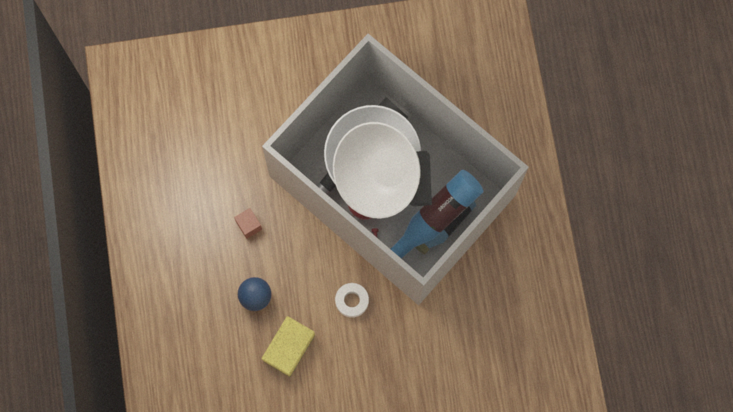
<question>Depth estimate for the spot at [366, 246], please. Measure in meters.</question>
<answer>2.58 meters</answer>
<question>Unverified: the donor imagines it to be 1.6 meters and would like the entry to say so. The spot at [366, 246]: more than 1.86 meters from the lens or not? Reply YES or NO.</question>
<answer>YES</answer>
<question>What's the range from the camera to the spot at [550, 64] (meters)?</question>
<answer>3.63 meters</answer>
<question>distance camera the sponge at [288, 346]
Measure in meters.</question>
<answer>2.62 meters</answer>
